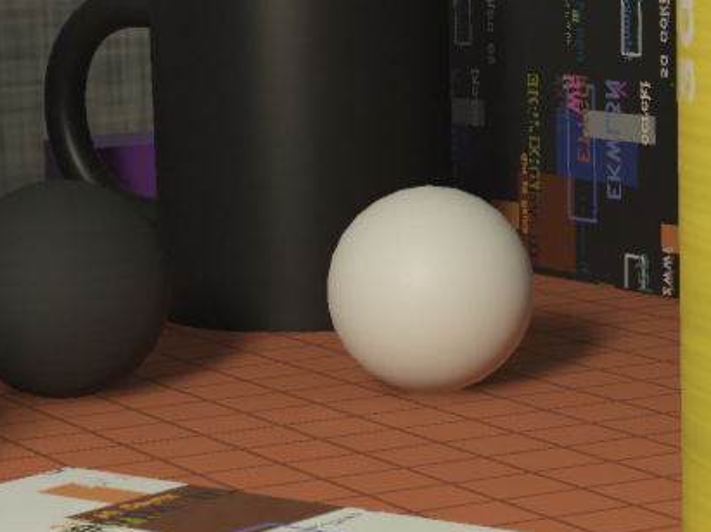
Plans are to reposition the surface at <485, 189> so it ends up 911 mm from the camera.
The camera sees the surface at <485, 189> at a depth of 760 mm.
